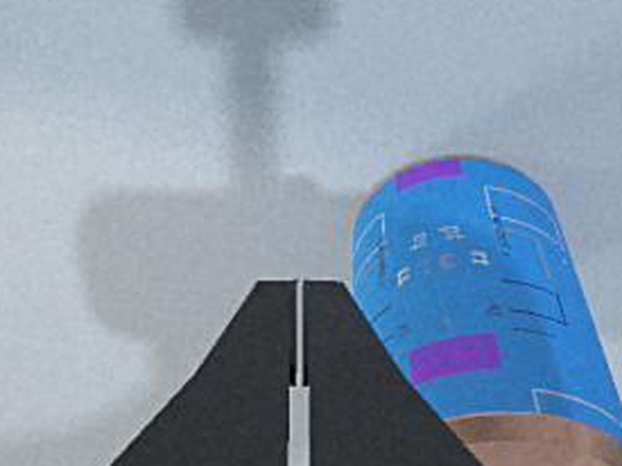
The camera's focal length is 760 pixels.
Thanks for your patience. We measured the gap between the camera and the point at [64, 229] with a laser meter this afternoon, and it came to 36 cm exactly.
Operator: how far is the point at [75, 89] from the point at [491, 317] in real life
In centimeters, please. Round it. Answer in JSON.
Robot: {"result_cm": 19}
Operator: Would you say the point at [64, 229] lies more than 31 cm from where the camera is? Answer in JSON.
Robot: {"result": true}
